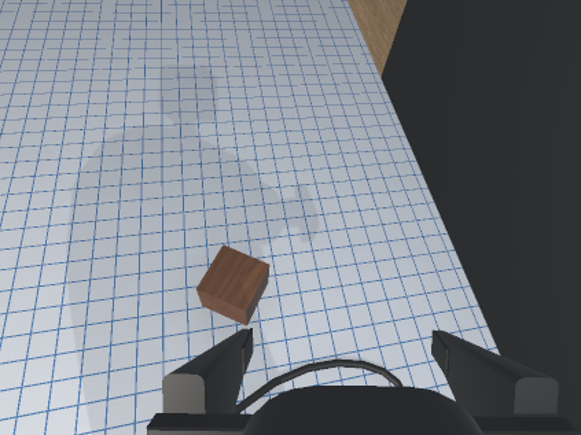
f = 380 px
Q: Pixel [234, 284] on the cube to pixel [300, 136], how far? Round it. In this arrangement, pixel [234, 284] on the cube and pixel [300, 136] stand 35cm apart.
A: You said it's 35cm.
